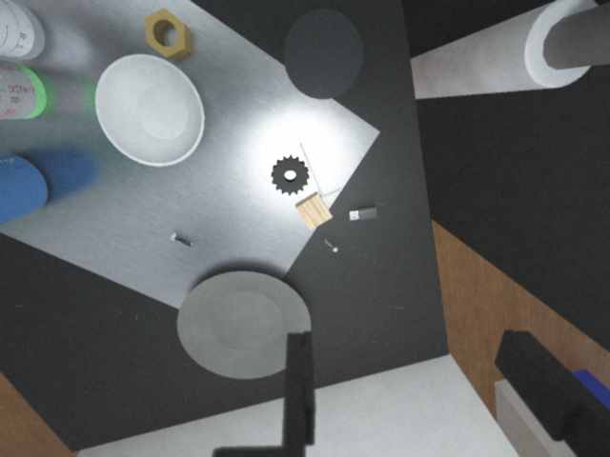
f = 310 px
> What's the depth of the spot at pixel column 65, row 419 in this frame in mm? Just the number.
523
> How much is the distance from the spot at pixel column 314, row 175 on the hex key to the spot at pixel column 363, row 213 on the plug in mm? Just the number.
84
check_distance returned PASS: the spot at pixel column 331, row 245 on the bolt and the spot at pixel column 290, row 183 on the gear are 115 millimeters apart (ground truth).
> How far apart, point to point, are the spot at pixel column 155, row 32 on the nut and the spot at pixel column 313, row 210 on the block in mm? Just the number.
270
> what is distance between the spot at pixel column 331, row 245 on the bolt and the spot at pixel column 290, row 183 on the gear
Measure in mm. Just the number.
115
